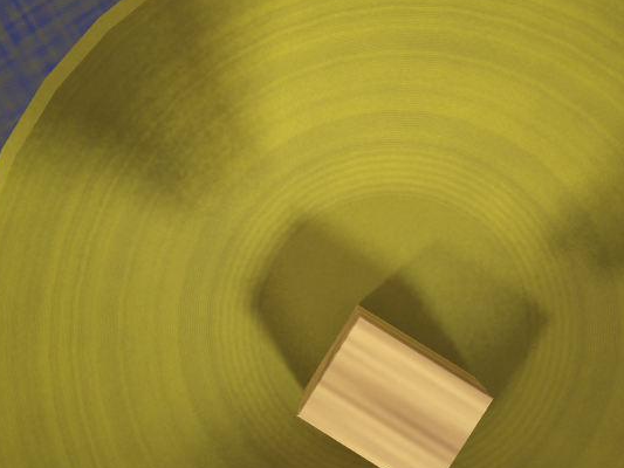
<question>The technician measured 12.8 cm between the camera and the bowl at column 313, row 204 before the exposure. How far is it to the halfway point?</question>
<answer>That would be 6.4 cm.</answer>
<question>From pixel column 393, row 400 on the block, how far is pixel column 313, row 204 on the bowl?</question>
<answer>Straight line: 4.2 cm.</answer>
